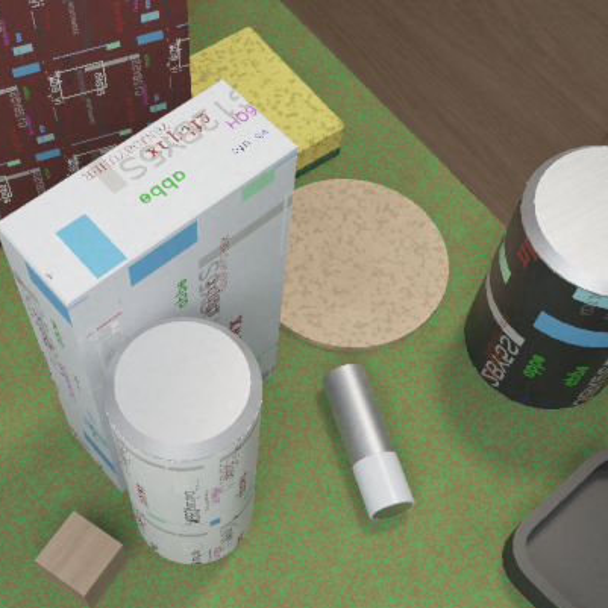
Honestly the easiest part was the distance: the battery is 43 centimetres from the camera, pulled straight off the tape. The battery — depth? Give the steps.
Depth = 43.0 cm (from the question)
Answer: 43.0 cm
